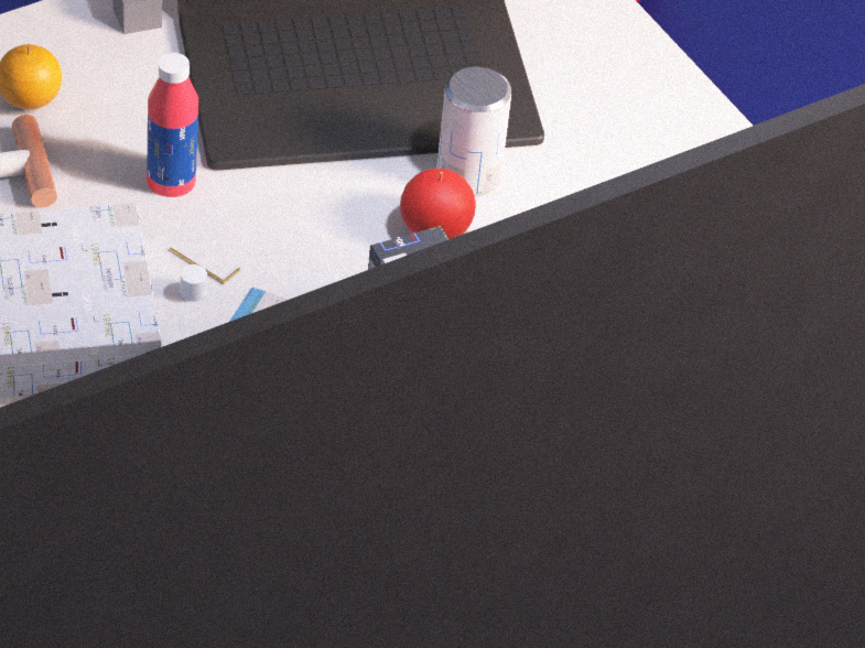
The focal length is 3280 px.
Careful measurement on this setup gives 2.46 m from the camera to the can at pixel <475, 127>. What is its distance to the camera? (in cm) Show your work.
Depth ≈ 246.0 cm, as given
There's nothing to calculate: the depth is 246.0 cm.
